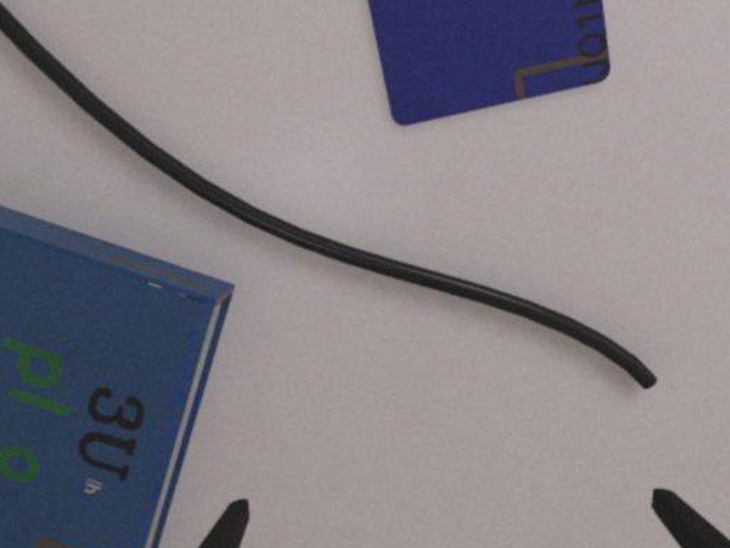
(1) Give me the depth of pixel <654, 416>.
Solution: ~145 mm.
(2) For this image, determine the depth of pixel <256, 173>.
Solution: ~137 mm.
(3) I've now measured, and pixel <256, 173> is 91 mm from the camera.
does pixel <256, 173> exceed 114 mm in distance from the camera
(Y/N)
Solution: N.
